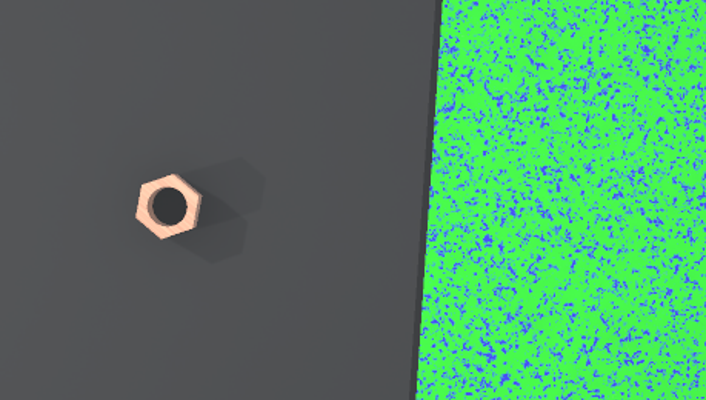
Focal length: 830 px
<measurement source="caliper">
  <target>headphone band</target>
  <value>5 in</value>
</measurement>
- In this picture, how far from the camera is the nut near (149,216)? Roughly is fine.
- Depth: 7 in.
